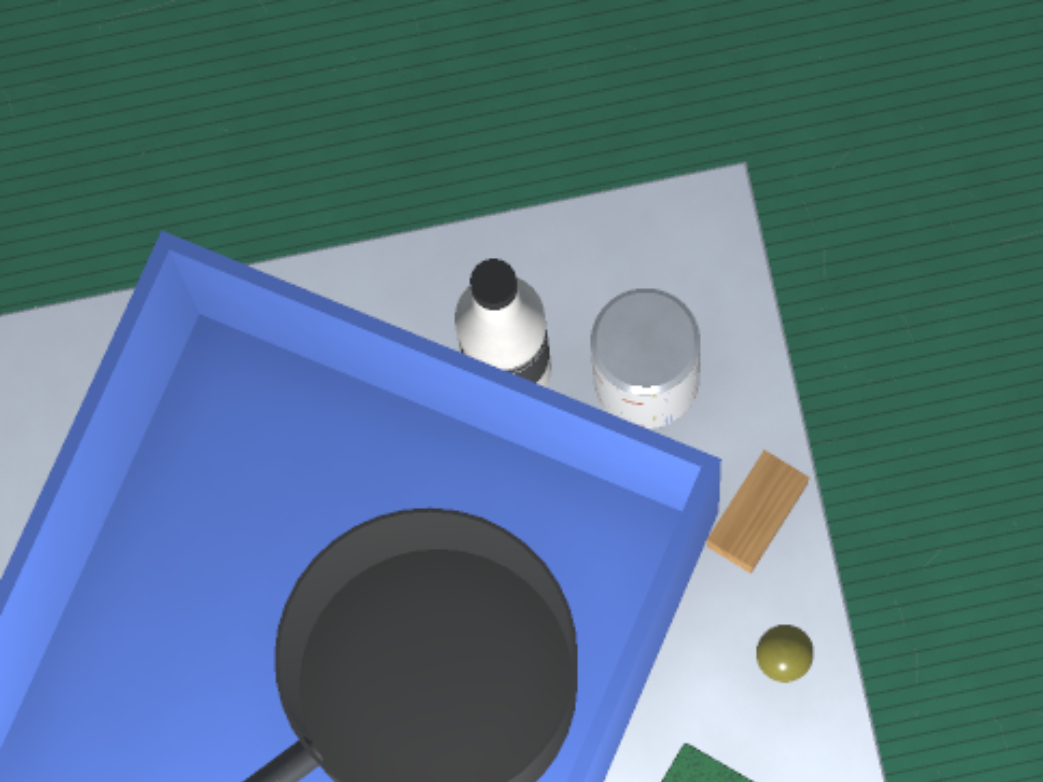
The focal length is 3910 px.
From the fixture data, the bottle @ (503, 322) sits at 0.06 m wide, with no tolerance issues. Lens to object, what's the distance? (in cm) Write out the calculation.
Actual size = 6.0 cm (given)
Endpoints: (460, 297), (545, 332)
Apparent size = sqrt((545 - 460)**2 + (332 - 297)**2) = 92 px
Depth = focal length * actual size / apparent size = 3910 * 6.0 / 92 = 255.0 cm
